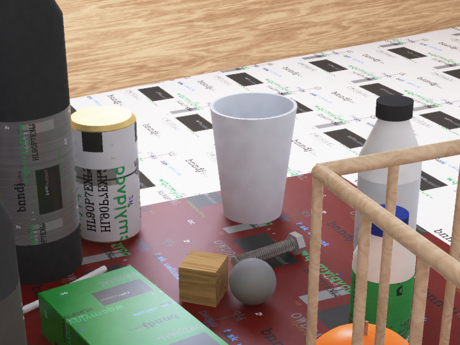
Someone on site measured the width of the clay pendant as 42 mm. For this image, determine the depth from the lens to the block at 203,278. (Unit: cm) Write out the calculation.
Actual span ≈ 4.5 cm
Opposite edges: (179, 274), (228, 282)
Apparent span = sqrt((228 - 179)^2 + (282 - 274)^2) = 50 px
Focal length ≈ 940 px
Depth = focal length * actual span / apparent span = 940 * 4.5 / 50 = 84.6 cm
